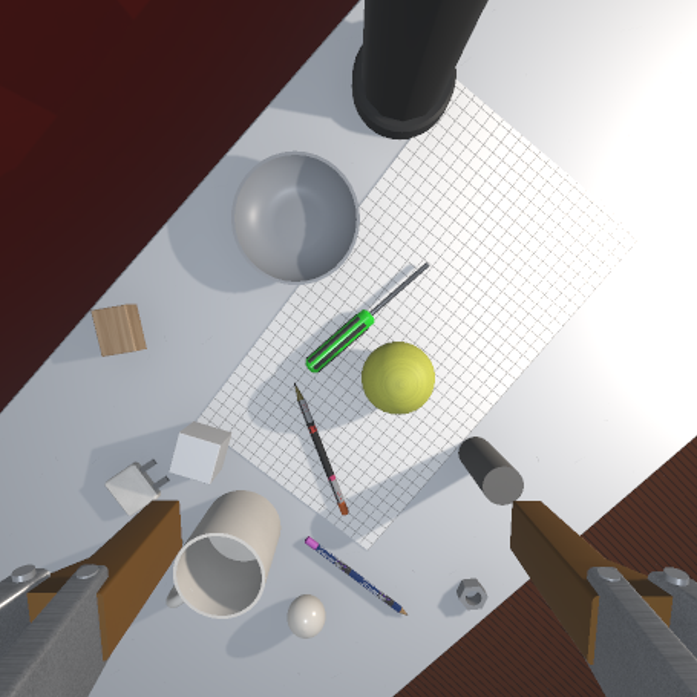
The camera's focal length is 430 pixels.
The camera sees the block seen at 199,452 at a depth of 39.6 cm.
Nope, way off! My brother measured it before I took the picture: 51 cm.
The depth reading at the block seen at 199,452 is 51 cm.
